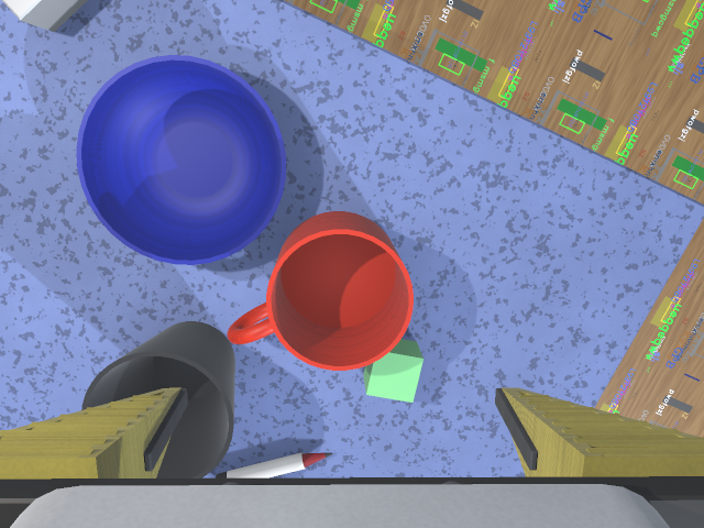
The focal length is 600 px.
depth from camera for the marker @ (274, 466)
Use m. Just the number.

0.46

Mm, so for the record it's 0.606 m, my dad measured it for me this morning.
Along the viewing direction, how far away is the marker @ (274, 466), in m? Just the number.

0.606

